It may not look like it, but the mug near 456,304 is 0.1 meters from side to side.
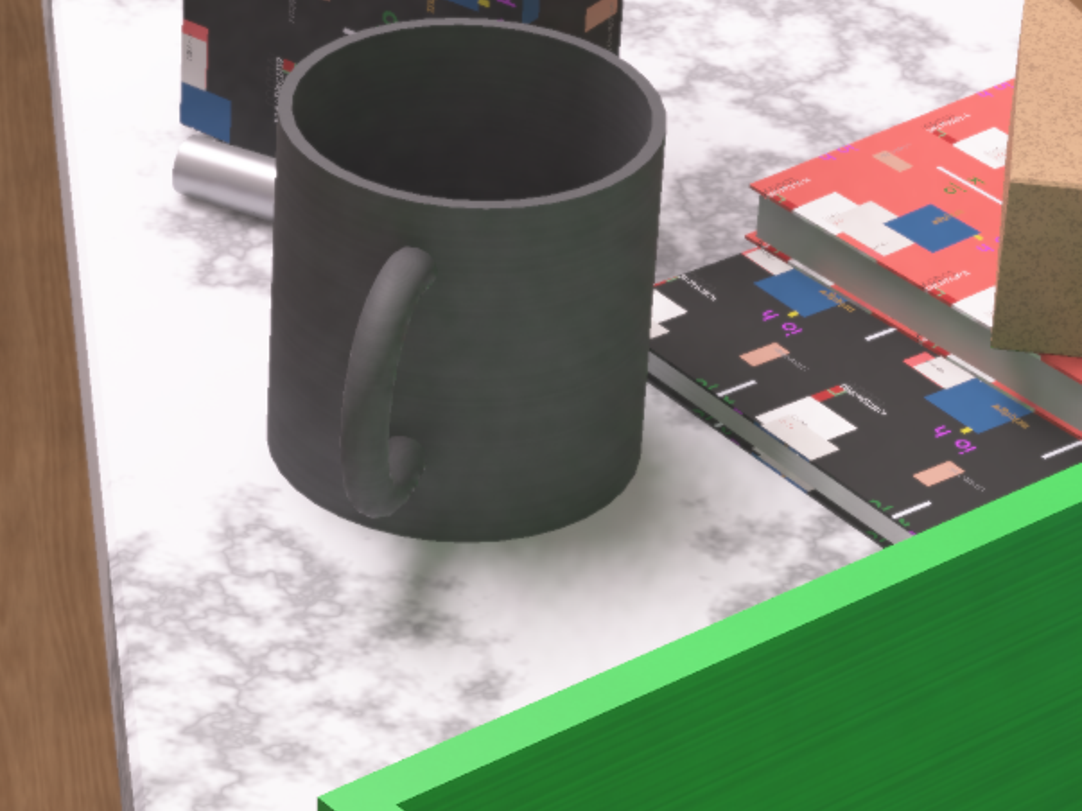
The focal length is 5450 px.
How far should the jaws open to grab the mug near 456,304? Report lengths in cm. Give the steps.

Physical size: about 10.0 cm (given)
Answer: 10.0 cm
